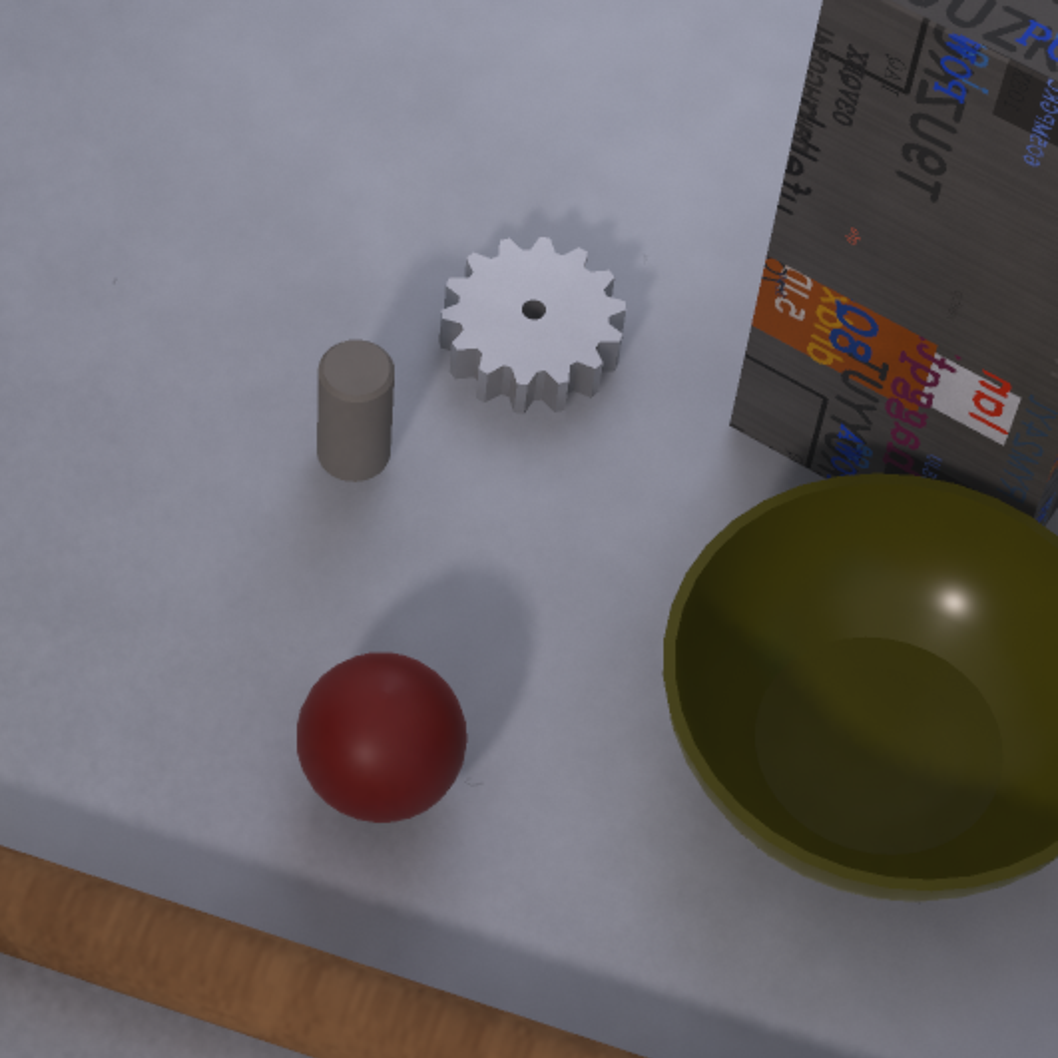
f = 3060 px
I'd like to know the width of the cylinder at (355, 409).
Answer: Around 0.8 inches
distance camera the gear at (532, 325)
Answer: Around 33.1 inches
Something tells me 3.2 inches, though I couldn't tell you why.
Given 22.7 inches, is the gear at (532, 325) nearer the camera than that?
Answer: No
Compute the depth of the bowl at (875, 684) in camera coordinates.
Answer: Around 31.2 inches
